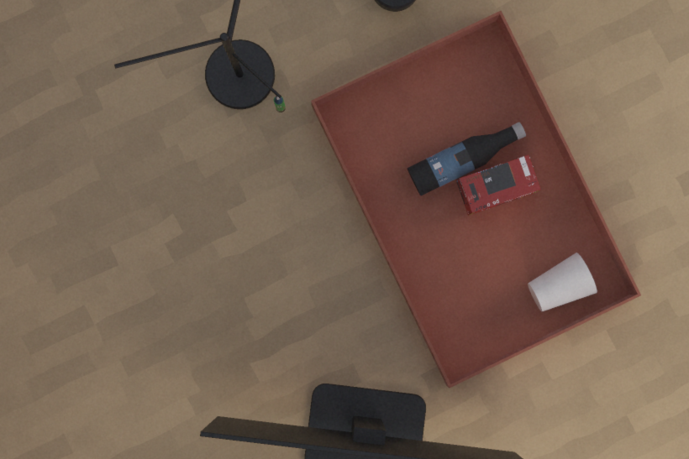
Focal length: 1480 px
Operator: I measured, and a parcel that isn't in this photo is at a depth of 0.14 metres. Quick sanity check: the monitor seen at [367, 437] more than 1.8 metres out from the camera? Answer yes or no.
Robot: Yes
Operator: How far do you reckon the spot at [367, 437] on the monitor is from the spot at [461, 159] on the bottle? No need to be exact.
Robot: 0.6 metres
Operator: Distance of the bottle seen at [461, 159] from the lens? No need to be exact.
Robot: 2.8 metres
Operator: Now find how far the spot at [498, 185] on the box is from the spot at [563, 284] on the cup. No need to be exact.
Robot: 0.2 metres
